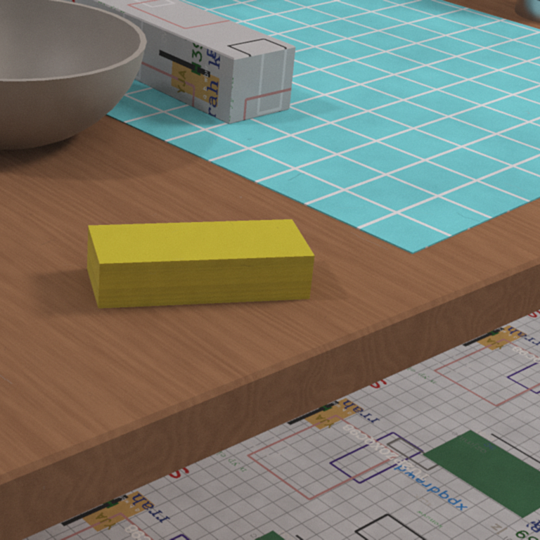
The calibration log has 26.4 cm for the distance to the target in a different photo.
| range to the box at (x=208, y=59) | 68.9 cm. |
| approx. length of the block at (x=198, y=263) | 9 cm. |
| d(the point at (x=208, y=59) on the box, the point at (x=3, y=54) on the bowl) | 11.2 cm. |
